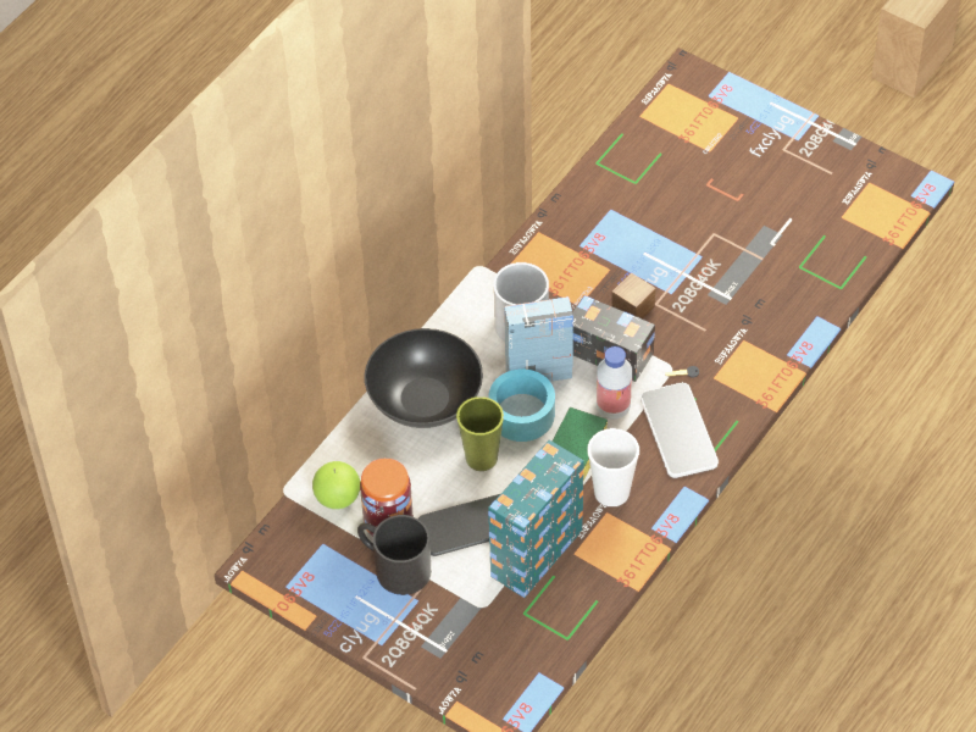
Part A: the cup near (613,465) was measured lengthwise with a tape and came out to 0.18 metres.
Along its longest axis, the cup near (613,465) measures 0.18 metres.
